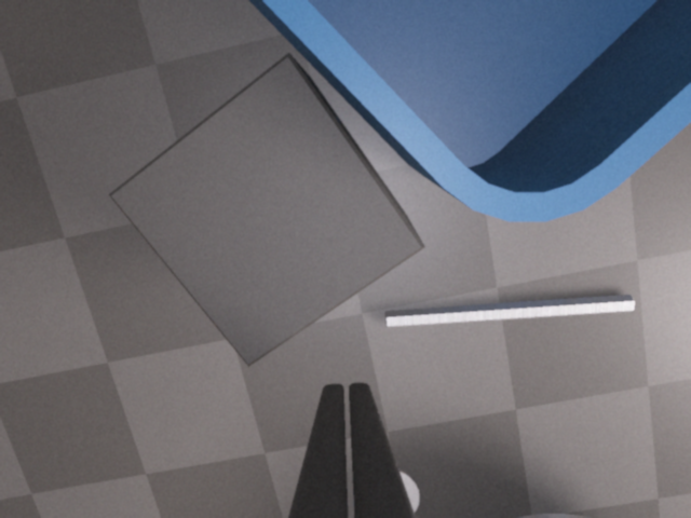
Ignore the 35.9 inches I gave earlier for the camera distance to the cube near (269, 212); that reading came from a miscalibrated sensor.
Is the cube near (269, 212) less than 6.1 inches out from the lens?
yes
